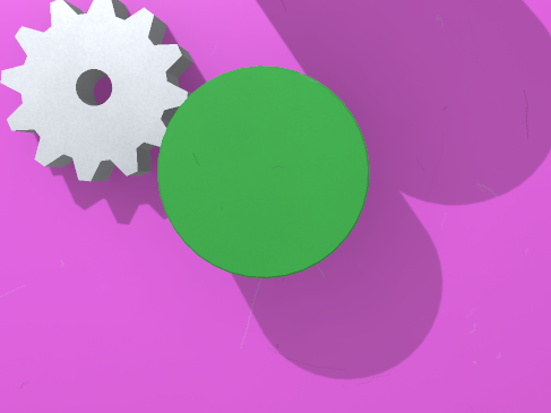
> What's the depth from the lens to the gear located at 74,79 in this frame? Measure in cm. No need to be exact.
24
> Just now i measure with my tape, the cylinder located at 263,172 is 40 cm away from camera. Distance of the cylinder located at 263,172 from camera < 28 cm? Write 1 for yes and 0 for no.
0
